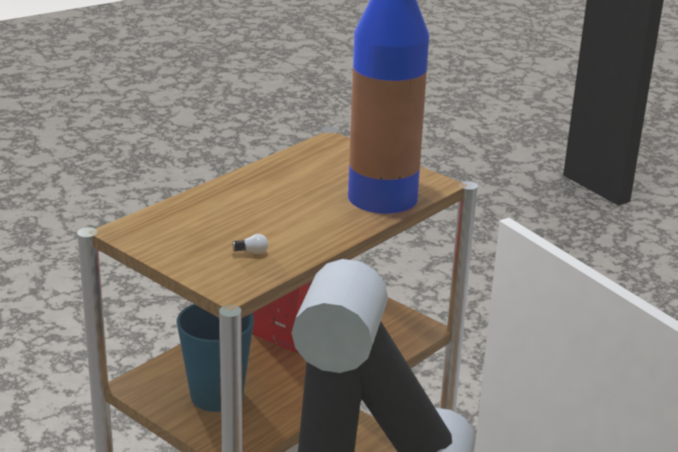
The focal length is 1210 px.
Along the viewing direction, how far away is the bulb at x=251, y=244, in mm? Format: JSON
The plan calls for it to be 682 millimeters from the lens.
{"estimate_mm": 1178}
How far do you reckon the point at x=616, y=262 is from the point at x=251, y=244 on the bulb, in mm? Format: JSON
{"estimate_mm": 2838}
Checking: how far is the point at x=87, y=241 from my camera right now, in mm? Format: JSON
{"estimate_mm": 1212}
